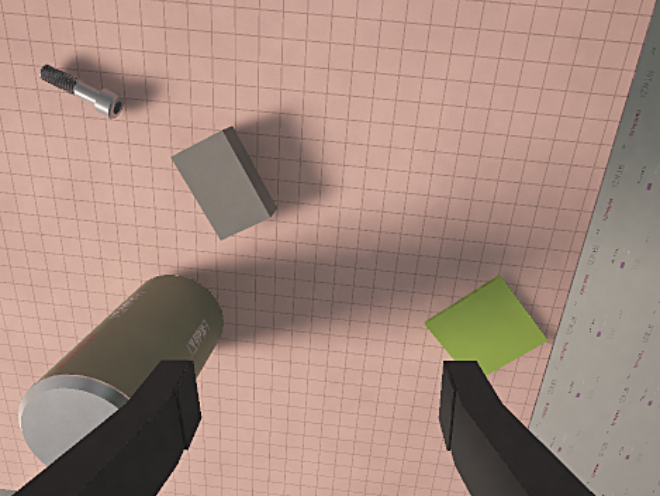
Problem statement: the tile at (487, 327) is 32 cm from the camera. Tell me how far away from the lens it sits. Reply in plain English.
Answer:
Using the given value, 32 cm.
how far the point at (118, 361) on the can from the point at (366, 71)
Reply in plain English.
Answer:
20.5 cm
